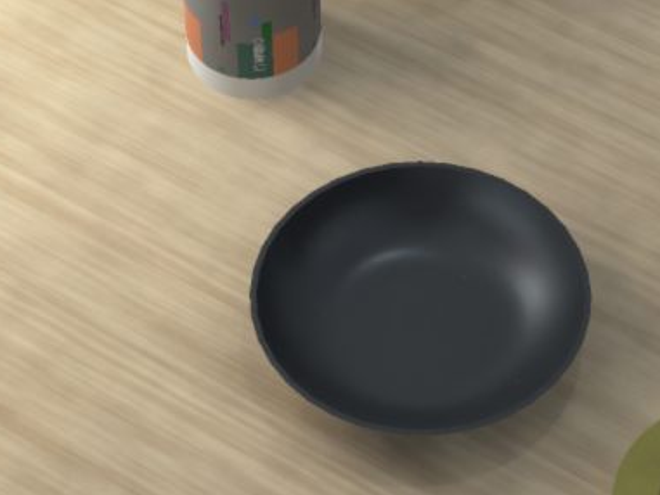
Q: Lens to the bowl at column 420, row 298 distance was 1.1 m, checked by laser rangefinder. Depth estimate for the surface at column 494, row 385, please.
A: 1.07 m
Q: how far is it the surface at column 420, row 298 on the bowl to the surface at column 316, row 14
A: 0.12 m
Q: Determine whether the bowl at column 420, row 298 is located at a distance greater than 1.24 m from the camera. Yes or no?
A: no
